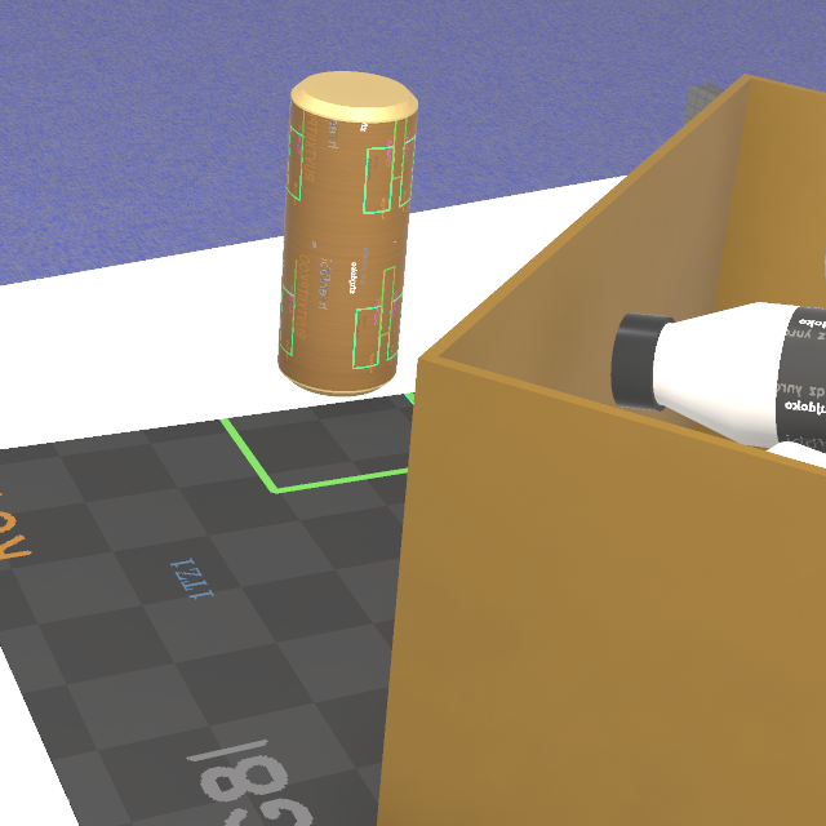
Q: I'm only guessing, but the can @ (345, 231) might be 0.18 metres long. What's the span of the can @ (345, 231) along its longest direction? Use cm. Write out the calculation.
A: Distance ≈ 81.8 cm
Edge pixels: (333, 395), (356, 73)
Size in the image = √((356 − 333)² + (395 − 73)²) = 323 px
Focal length ≈ 1900 px
Physical size = distance × size in the image / focal length = 81.8 × 323 / 1900 = 13.9 cm
